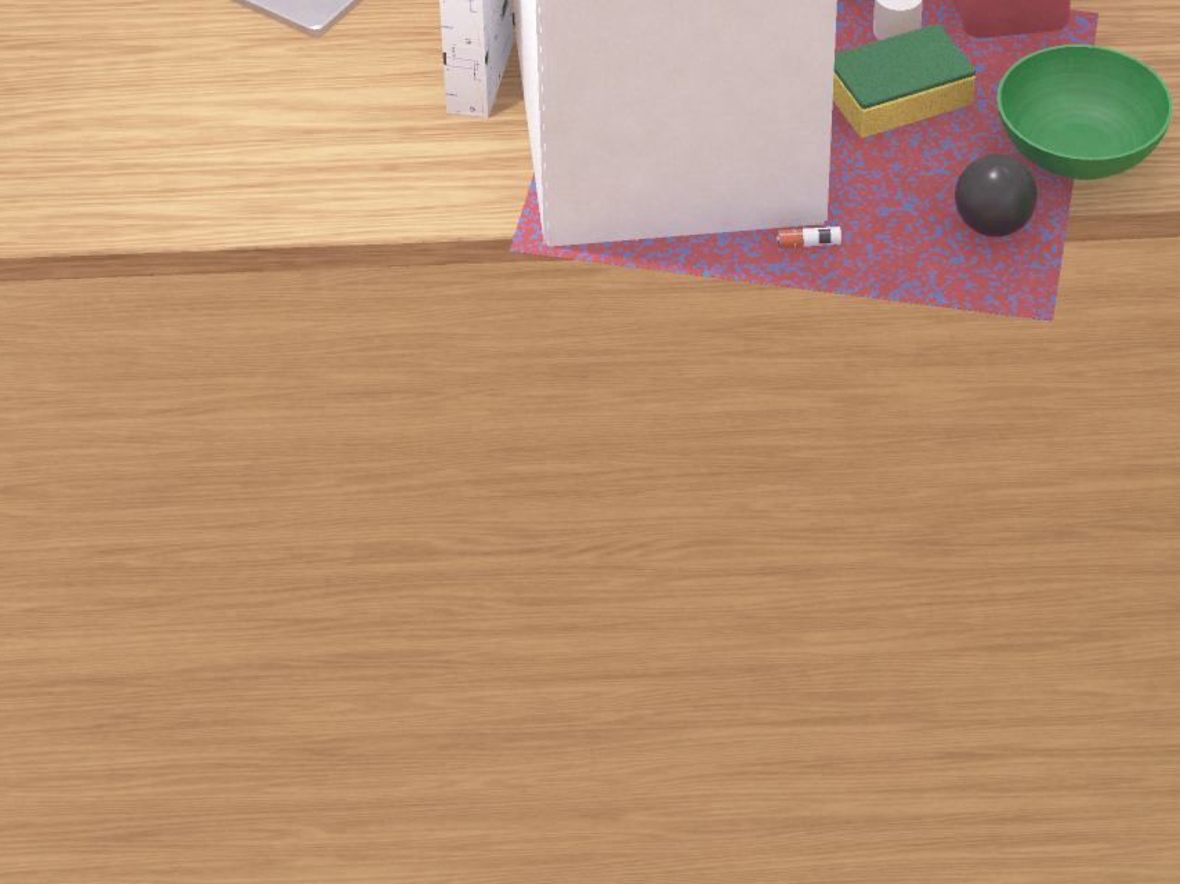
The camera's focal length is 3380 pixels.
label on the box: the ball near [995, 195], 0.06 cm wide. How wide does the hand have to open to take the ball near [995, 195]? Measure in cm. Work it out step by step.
0.06 cm can't be right, so I'll go by the picture.
Depth ≈ 270.3 cm
Edge pixels: (966, 224), (1024, 167)
Apparent span = sqrt((1024 - 966)^2 + (224 - 167)^2) = 81 px
Physical span = depth * apparent span / focal length = 270.3 * 81 / 3380 = 6.5 cm
